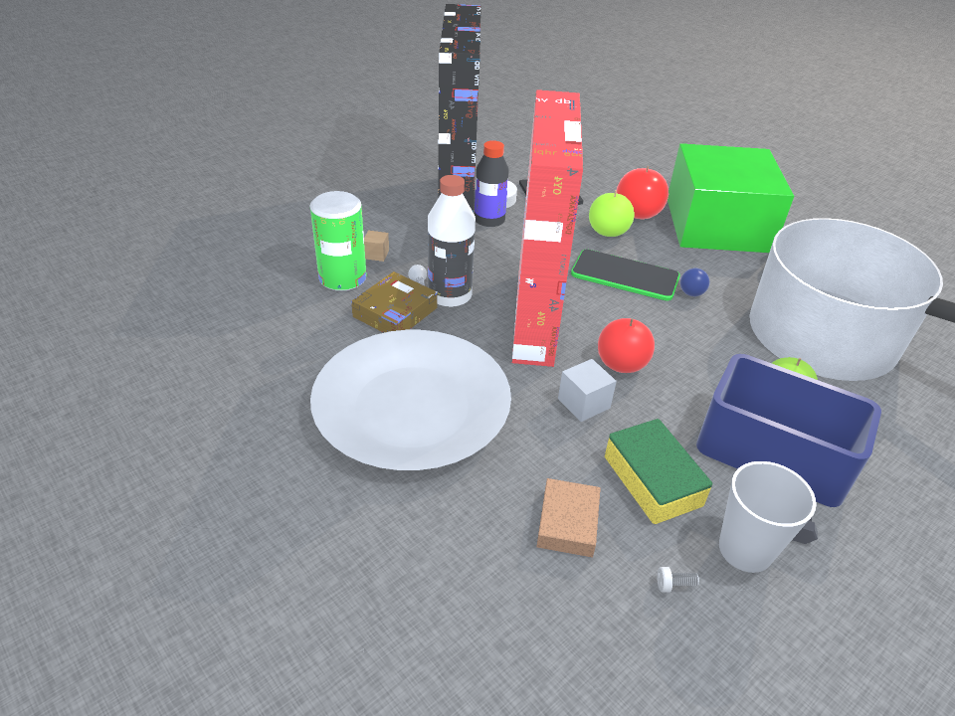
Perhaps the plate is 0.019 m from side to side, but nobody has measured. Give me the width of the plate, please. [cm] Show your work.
Depth ≈ 84.0 cm
Endpoints: (310, 400), (510, 400)
Size in the image = 510 - 310 = 200 px
Focal length ≈ 740 px
Real size = depth * size in the image / focal length = 84.0 * 200 / 740 = 22.7 cm
